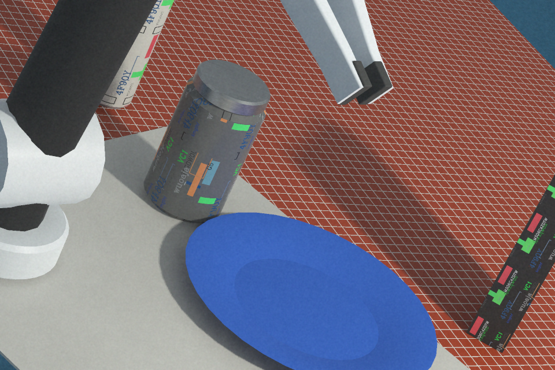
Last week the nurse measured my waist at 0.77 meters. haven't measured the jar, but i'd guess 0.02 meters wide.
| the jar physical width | 0.08 meters |
